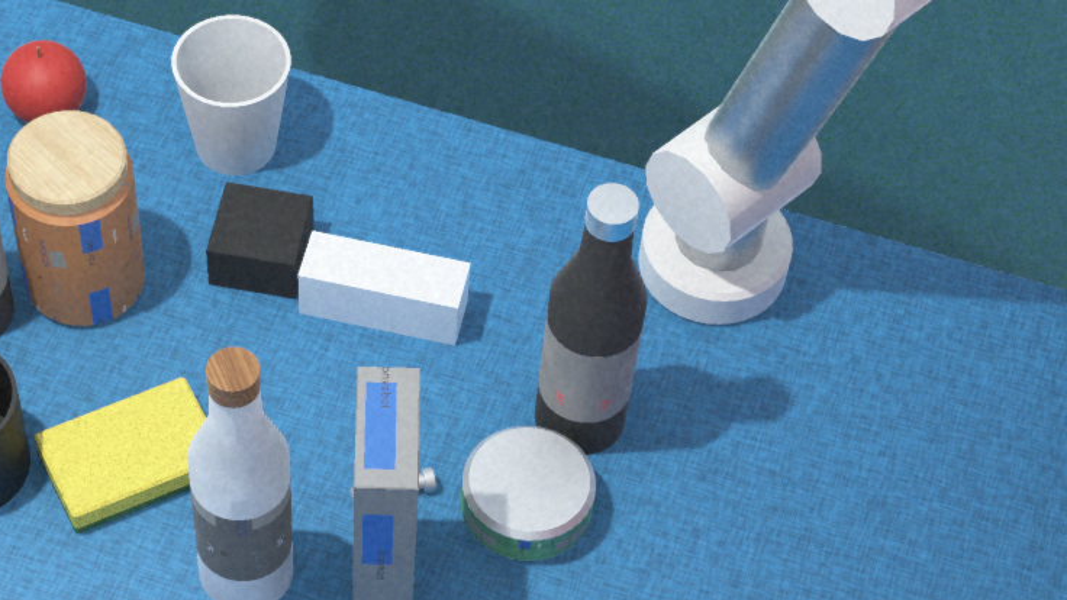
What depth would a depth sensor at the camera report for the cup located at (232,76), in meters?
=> Around 1.72m.
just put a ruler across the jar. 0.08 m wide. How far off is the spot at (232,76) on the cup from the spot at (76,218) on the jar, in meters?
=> Around 0.22m.
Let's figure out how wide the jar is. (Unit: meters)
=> 0.08m.
